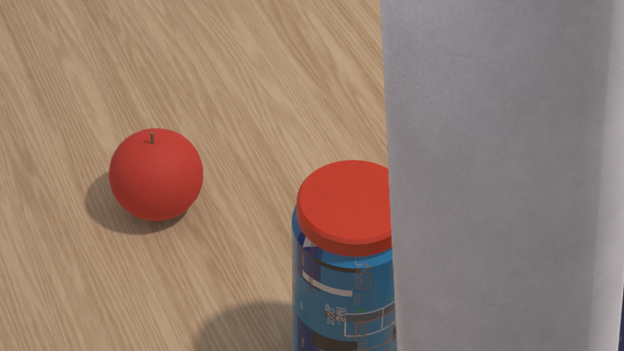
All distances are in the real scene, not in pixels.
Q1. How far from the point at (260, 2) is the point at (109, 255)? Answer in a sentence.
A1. The 3D distance between the point at (109, 255) and the point at (260, 2) comes to 314mm.

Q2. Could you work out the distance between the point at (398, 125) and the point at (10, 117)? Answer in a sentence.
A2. From the point at (398, 125) to the point at (10, 117) it is 763mm.

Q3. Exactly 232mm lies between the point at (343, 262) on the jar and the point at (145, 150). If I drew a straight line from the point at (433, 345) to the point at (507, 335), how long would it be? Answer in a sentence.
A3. The direct distance between the point at (433, 345) and the point at (507, 335) works out to 26mm.

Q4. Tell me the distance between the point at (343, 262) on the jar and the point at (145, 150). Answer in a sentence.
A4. The point at (343, 262) on the jar and the point at (145, 150) are 232mm apart.

